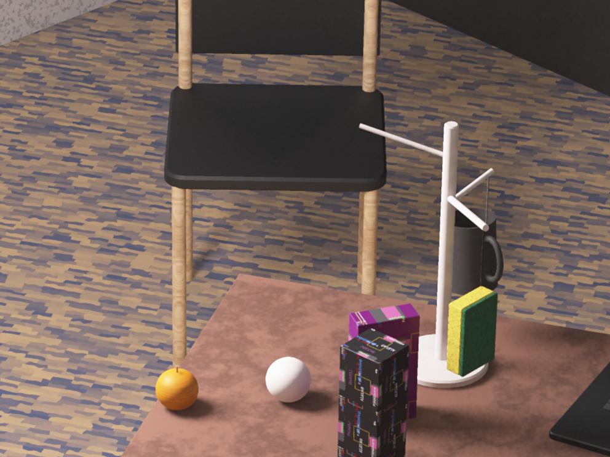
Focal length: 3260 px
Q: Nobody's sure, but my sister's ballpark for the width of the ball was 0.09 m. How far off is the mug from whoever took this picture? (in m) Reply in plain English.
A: Seen from the camera, the mug lies at a depth of 4.9 m.
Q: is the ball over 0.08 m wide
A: no
